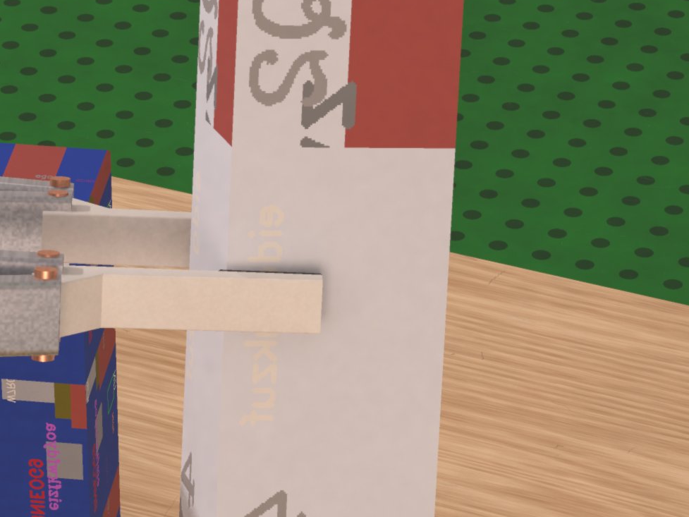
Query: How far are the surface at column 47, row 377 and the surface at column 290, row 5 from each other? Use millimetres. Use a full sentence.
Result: As the crow flies, the surface at column 47, row 377 to the surface at column 290, row 5 is 200 mm.
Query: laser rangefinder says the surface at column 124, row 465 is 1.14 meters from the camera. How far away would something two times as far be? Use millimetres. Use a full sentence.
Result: That would be 2280 mm.
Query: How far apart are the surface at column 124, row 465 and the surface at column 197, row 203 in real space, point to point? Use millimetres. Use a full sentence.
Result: The surface at column 124, row 465 and the surface at column 197, row 203 are 364 mm apart.
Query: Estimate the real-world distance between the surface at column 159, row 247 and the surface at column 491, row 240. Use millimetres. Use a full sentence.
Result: The direct distance between the surface at column 159, row 247 and the surface at column 491, row 240 works out to 2057 mm.
